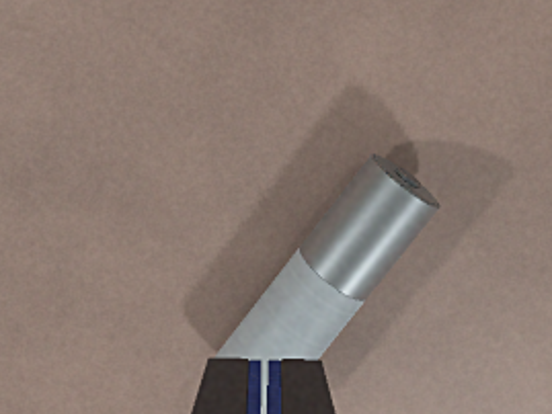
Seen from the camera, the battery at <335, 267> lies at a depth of 24.6 cm.
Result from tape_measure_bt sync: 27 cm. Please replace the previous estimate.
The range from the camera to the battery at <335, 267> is 27 cm.
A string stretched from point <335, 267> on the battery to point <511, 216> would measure 5.7 cm.
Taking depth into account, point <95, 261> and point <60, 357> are 3.2 cm apart.
